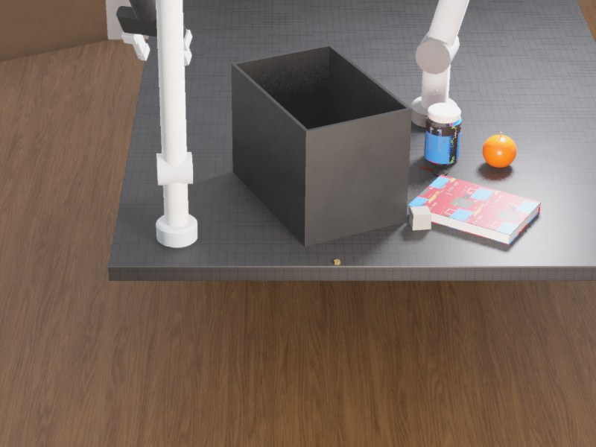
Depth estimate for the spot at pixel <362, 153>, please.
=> around 2.59 m
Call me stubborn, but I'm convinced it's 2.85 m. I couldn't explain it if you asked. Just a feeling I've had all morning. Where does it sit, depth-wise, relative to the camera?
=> around 2.59 m
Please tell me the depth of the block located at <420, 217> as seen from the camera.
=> around 2.67 m
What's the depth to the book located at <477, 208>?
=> around 2.7 m
